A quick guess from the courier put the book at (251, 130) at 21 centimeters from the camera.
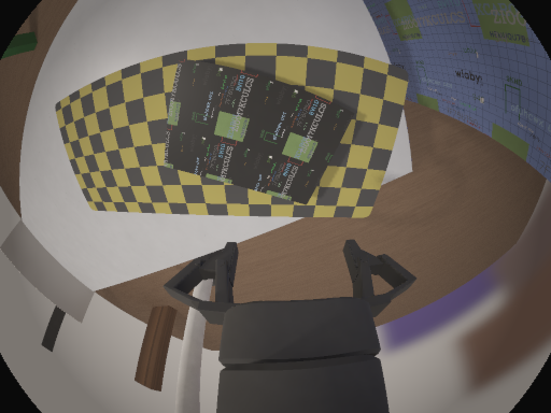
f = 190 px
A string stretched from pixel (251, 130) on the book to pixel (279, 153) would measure 4.8 centimeters.
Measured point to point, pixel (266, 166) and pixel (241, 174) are 3.8 centimeters apart.
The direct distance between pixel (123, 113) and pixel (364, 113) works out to 38 centimeters.
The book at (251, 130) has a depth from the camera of 23.2 centimeters.
